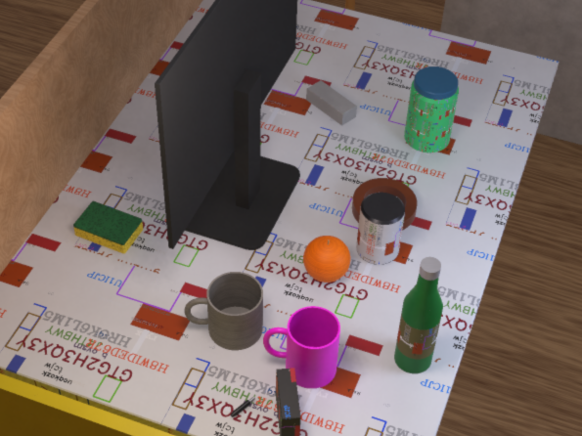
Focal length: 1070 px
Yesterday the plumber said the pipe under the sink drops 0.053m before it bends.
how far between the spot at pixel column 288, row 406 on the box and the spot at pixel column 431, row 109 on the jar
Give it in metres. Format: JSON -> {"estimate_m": 0.66}
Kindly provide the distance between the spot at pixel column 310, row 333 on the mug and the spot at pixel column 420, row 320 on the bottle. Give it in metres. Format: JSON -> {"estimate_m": 0.19}
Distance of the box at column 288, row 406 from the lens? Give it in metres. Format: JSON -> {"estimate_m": 1.56}
